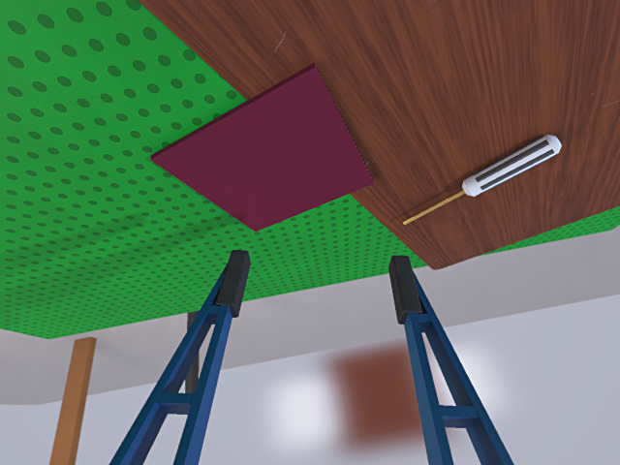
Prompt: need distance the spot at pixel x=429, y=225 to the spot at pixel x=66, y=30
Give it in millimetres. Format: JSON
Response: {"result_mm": 262}

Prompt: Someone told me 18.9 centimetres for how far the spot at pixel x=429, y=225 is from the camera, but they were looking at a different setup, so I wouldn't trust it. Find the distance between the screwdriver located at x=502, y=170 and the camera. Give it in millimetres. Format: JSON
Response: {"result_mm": 203}

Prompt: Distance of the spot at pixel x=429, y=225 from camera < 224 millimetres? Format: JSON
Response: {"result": false}

